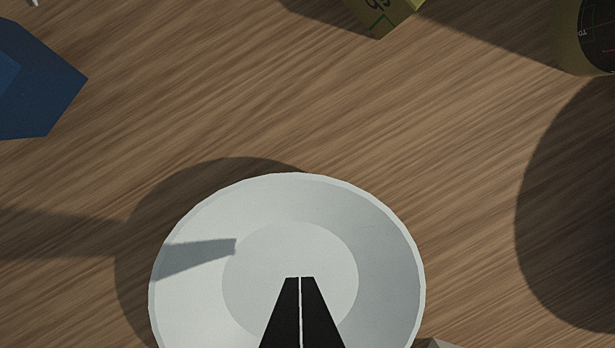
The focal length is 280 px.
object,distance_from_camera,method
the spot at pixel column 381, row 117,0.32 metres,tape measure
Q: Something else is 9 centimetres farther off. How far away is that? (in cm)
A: 41 centimetres
